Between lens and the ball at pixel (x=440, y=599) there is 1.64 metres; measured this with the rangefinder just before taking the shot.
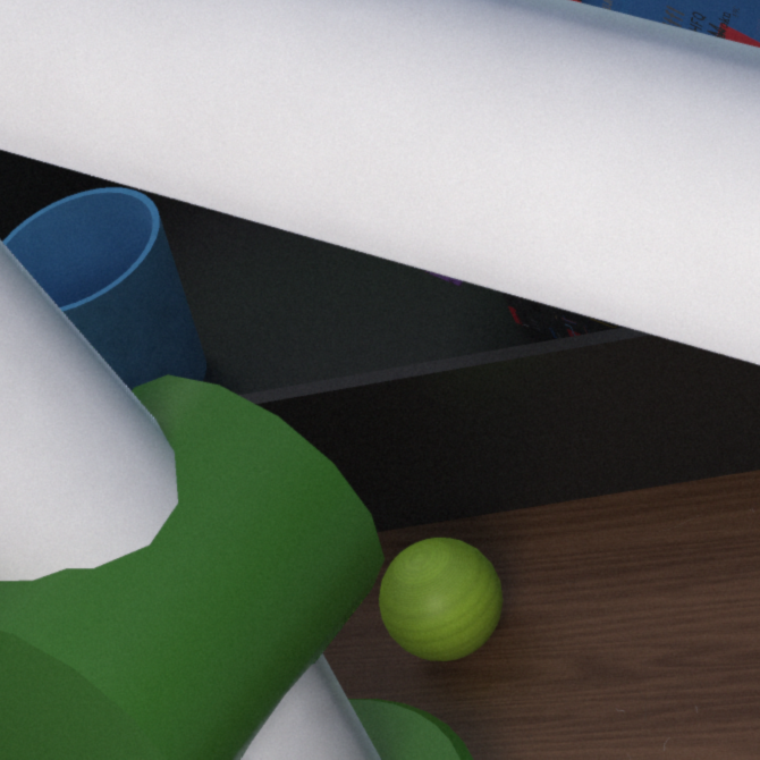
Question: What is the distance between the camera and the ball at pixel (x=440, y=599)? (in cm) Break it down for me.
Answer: Distance = 164.0 cm (your figure)
Answer: 164.0 cm
